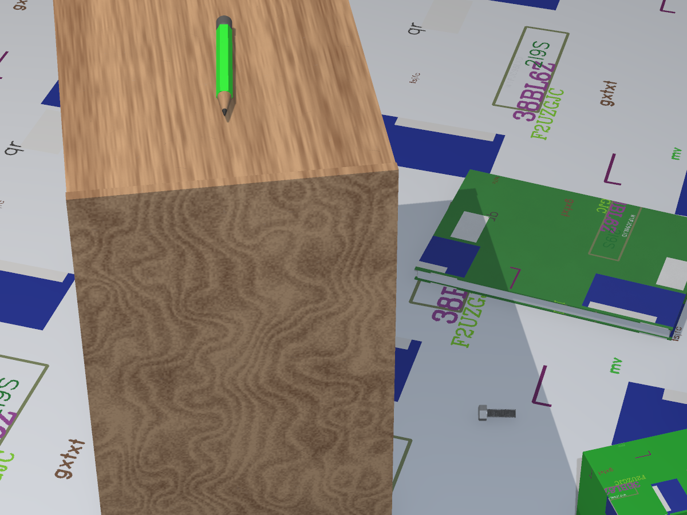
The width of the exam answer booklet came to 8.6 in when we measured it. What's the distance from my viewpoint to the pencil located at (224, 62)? approximately 44.7 in
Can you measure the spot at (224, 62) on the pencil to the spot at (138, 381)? approximately 7.4 in
